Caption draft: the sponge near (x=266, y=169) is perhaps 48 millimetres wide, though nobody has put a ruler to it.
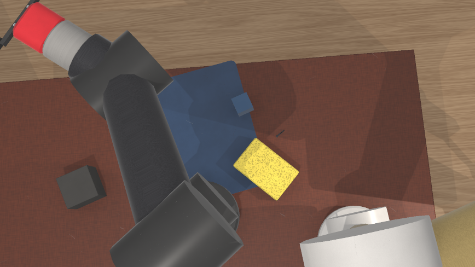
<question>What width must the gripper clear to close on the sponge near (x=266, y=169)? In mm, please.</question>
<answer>72 millimetres</answer>
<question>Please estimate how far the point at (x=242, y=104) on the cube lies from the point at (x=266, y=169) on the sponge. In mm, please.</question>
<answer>138 millimetres</answer>
